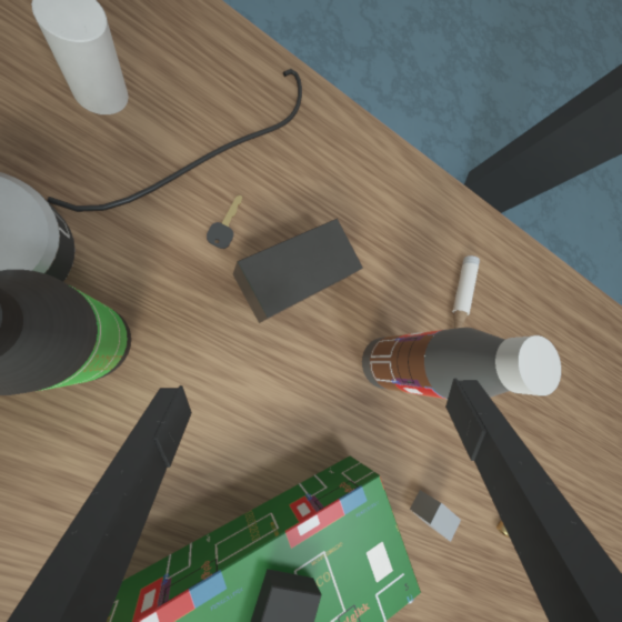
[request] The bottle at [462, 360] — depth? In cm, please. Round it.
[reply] Roughly 18 cm
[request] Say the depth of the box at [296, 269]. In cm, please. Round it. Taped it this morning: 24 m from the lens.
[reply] I think there's been a mix-up: it looks like 24 cm, not 24 m.
